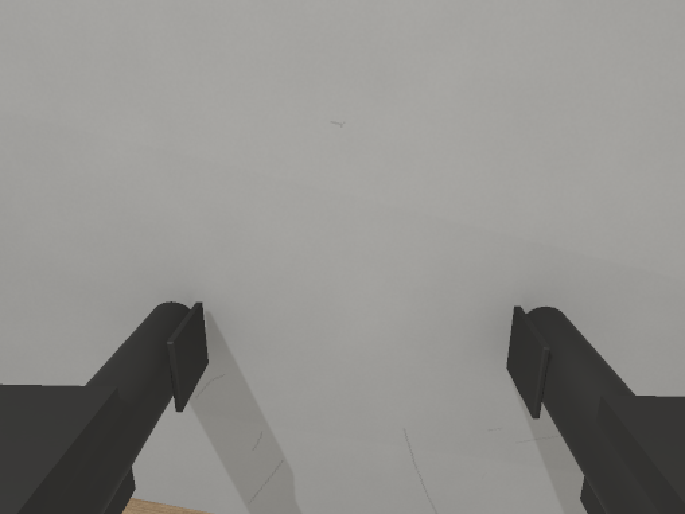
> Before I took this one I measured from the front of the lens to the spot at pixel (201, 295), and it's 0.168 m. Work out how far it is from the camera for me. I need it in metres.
0.168 m
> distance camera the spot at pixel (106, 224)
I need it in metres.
0.16 m
